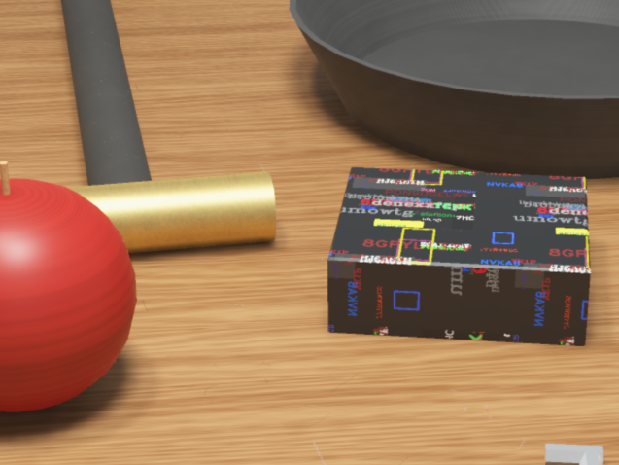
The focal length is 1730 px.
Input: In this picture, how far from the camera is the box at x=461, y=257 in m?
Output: It's about 0.585 m away.
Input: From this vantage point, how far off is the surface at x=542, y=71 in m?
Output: Close to 0.814 m.
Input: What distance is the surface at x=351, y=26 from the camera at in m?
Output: It's 0.831 m away.
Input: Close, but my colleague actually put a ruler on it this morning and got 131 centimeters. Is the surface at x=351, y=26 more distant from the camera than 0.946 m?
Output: yes
